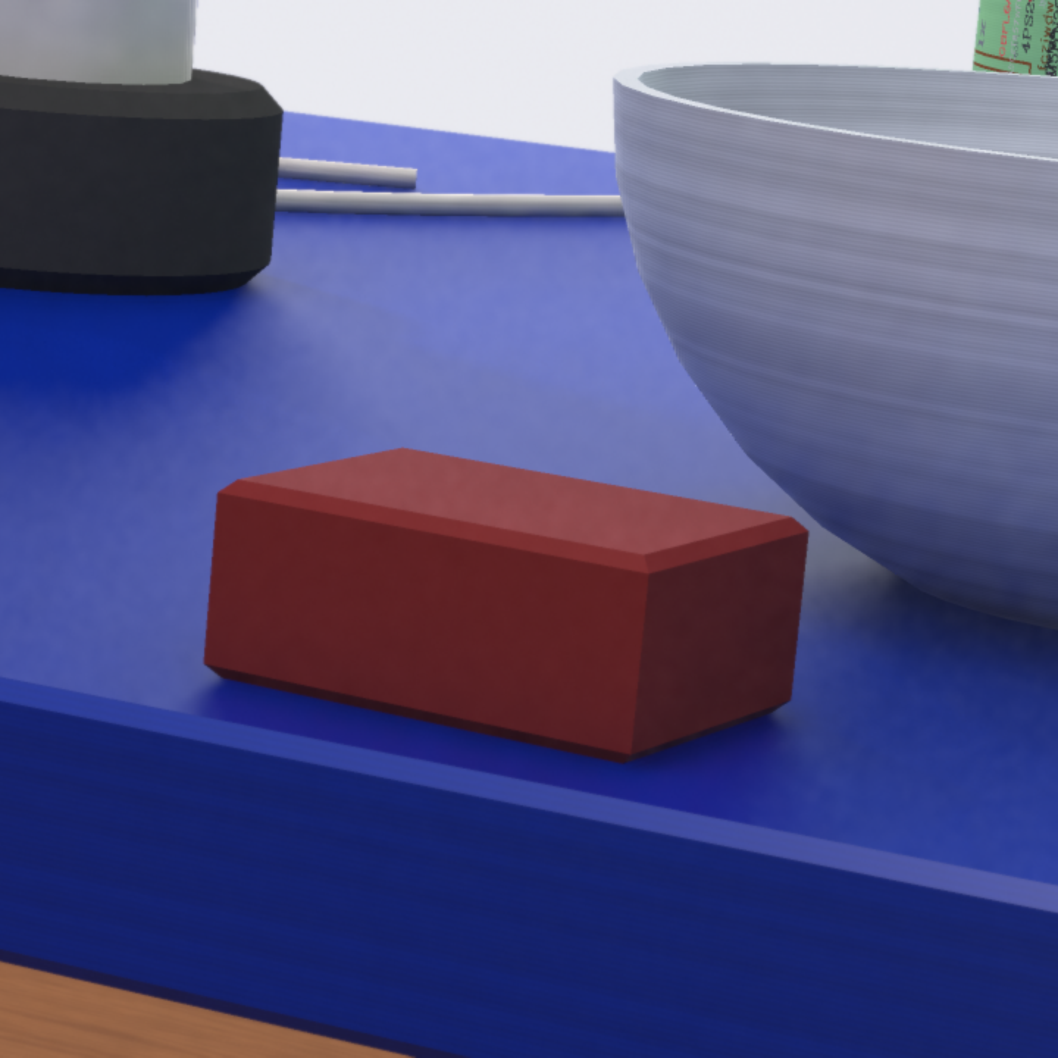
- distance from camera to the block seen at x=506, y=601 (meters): 0.442
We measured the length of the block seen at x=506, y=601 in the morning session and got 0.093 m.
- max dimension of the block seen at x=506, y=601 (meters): 0.093
